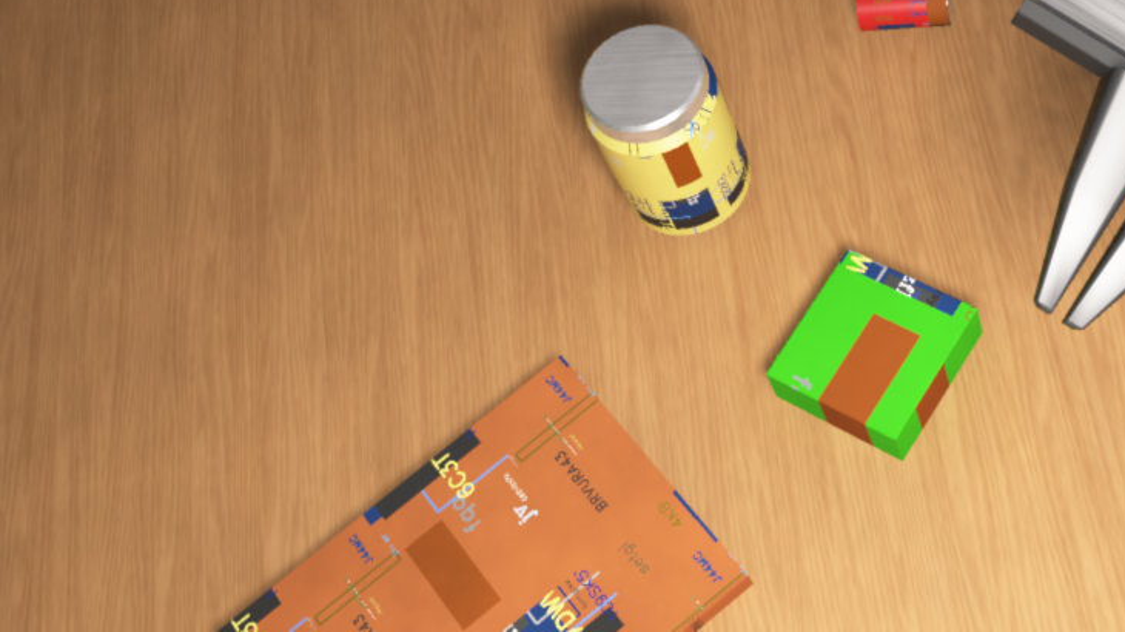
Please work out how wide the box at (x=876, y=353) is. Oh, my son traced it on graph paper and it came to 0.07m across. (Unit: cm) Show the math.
Real size = 7.0 cm (given)
No estimate is needed, so the answer is 7.0 cm.
